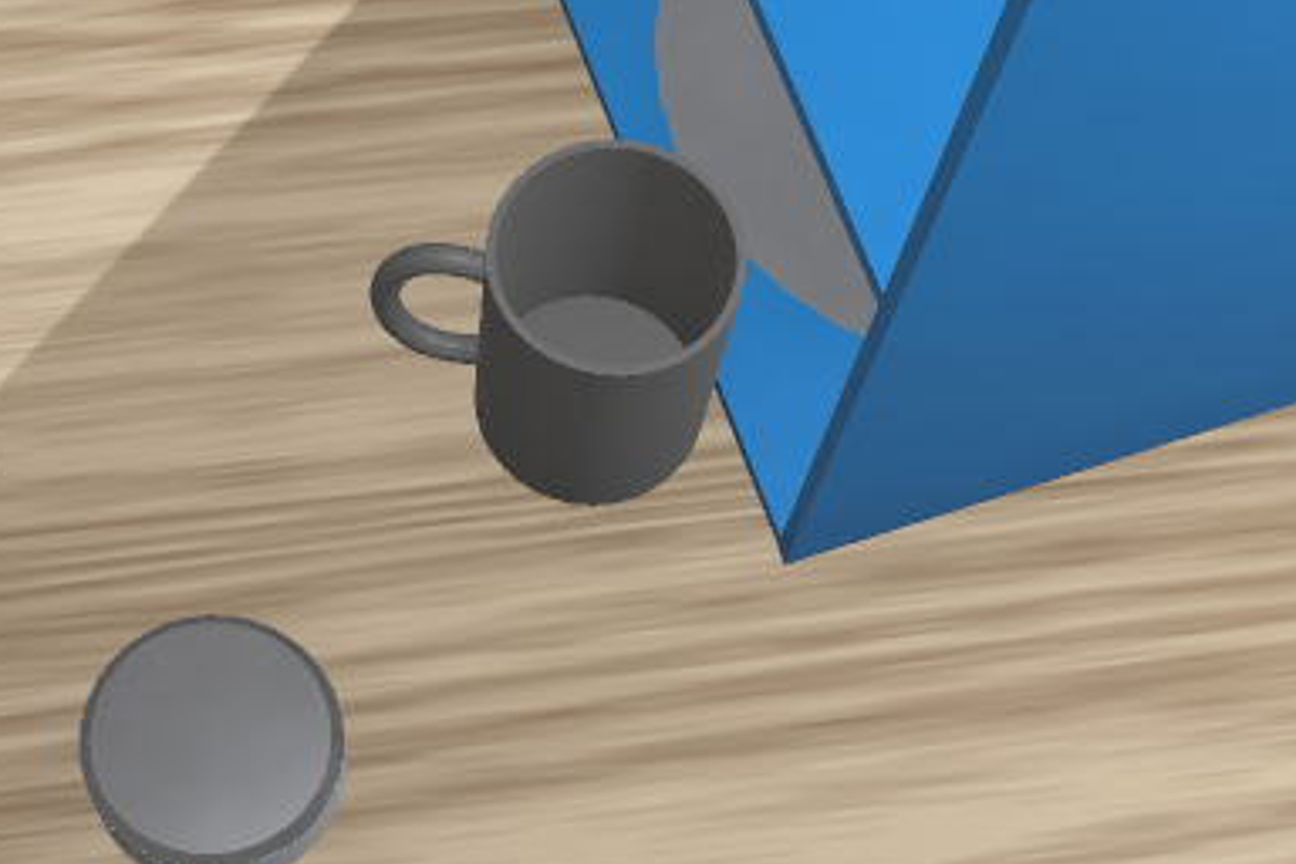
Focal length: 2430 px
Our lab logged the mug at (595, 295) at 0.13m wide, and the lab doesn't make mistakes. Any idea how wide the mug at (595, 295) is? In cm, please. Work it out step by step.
Actual size = 13.0 cm (your figure)
So the width is 13.0 cm.
